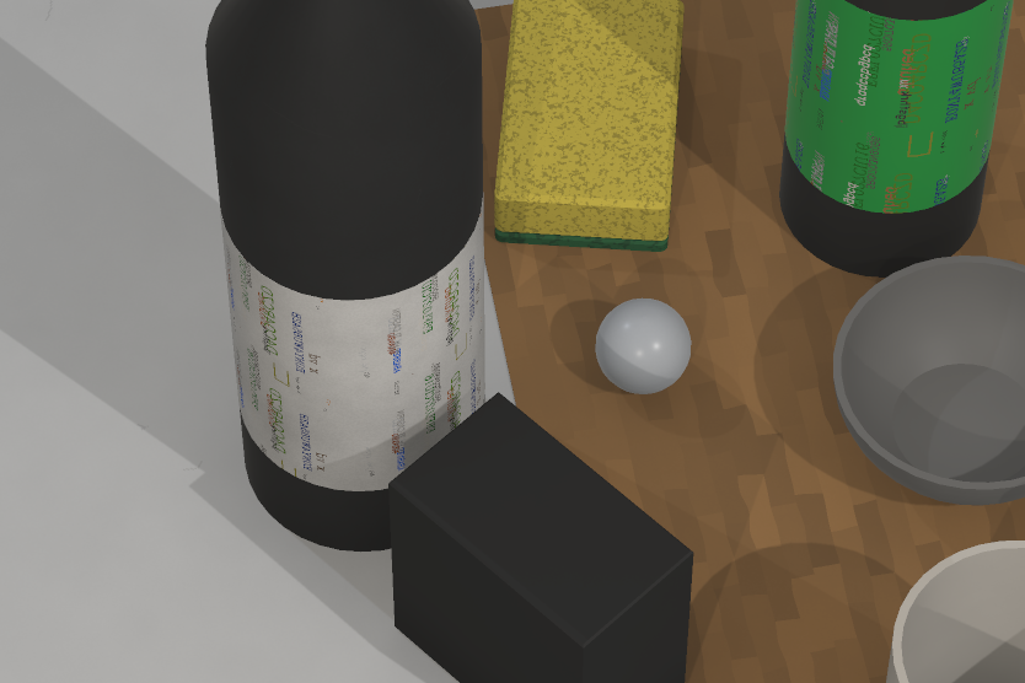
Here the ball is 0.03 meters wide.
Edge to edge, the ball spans 0.03 meters.
